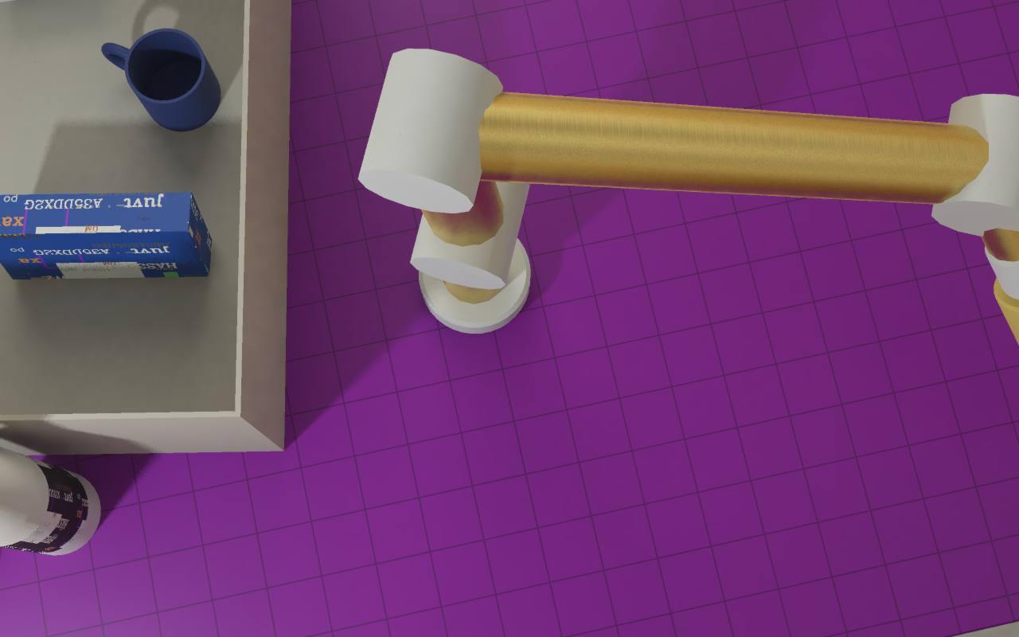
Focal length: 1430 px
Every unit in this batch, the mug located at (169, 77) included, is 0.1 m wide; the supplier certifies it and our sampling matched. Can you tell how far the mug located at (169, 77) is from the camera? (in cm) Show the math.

Real span = 10.0 cm (from the question)
Opposite edges: (141, 37), (206, 121)
Span in pixels = √((206 − 141)² + (121 − 37)²) = 106 px
Distance from the camera = focal length × real span ÷ span in pixels = 1430 × 10.0 ÷ 106 = 134.9 cm
